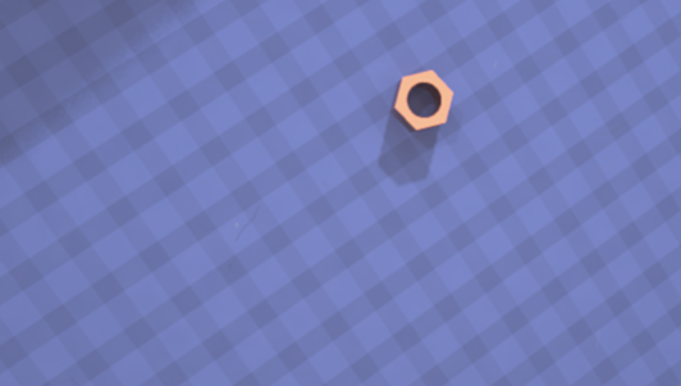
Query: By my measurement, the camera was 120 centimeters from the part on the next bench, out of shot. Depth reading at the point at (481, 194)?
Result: approximately 21.1 centimeters
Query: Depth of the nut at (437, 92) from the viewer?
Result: approximately 20.4 centimeters
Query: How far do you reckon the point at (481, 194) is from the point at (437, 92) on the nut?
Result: approximately 3.5 centimeters
